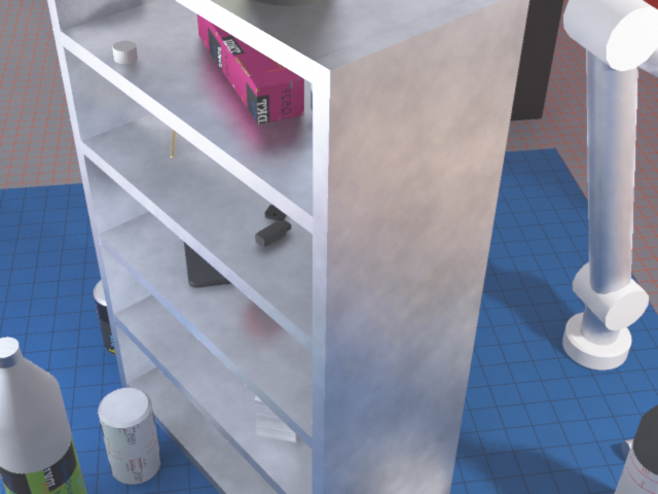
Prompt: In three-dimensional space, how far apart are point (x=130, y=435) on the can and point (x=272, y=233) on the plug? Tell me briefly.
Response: About 0.387 meters, straight-line.

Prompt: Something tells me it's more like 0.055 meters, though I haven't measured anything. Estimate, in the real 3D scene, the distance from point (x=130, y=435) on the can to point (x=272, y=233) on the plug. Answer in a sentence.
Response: My estimate is 0.387 meters.

